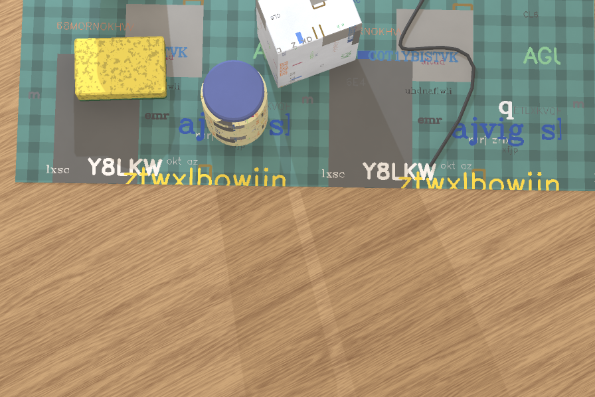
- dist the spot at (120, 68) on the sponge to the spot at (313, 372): 0.4 metres
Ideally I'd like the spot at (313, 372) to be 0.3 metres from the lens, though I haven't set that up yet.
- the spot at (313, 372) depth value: 1.8 metres
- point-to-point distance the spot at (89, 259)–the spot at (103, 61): 0.2 metres
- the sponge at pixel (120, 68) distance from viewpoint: 1.8 metres
